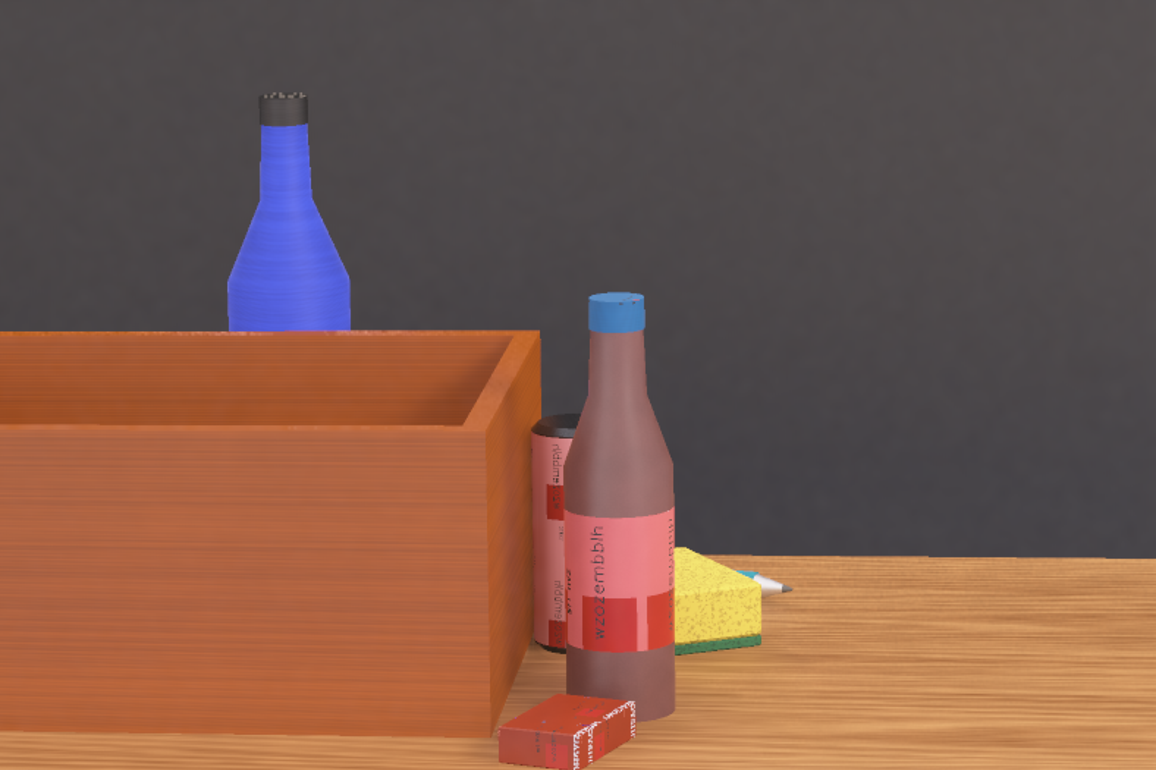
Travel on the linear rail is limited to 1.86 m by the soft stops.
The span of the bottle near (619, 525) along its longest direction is 0.22 m.
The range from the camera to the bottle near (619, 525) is 2.44 m.
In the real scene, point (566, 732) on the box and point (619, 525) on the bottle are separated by 0.13 m, point to point.
